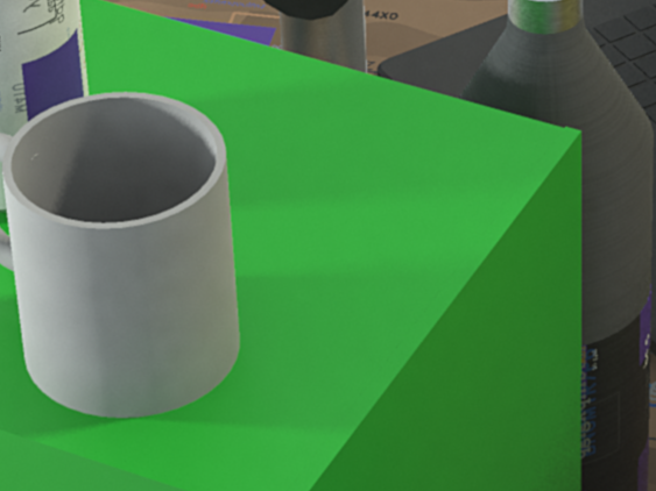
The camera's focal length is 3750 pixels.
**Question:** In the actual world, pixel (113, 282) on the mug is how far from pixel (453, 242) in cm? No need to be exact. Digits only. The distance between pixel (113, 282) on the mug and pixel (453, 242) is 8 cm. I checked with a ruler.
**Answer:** 8

